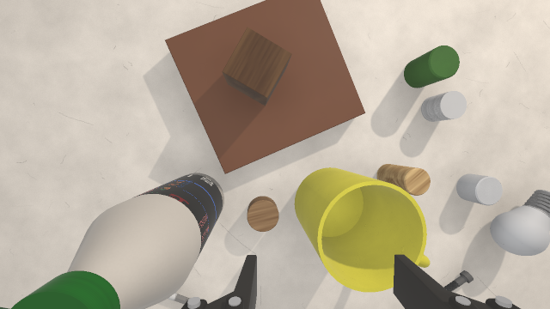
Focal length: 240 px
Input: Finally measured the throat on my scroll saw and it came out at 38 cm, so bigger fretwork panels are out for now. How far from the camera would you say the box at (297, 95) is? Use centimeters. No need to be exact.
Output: roughly 25 cm
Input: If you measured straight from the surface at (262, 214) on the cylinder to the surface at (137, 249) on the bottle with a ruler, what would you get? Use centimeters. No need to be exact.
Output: roughly 16 cm
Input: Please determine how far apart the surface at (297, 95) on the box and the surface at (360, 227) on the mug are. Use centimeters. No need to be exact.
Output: roughly 16 cm
